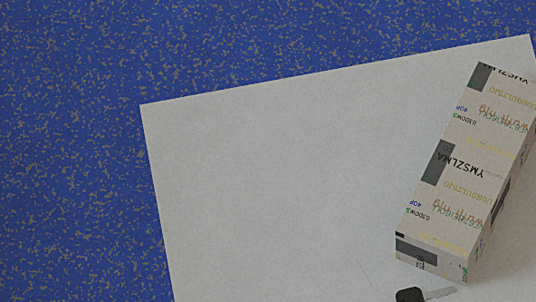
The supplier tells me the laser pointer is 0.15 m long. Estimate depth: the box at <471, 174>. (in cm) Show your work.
True span ≈ 19.3 cm
Edges: (425, 269), (517, 76)
Span in pixels = √((517 - 425)² + (269 - 76)²) = 214 px
Focal length ≈ 2080 px
Depth = focal length × true span / span in pixels = 2080 × 19.3 / 214 = 187.6 cm
